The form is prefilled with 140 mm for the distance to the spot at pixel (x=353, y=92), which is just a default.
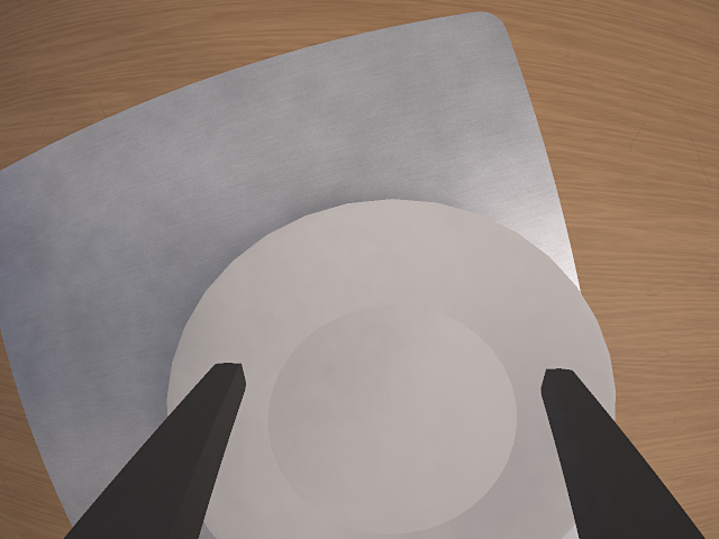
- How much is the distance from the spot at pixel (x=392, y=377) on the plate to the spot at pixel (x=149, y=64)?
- 177 mm
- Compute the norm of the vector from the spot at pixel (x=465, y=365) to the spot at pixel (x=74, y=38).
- 245 mm
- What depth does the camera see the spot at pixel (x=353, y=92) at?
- 183 mm
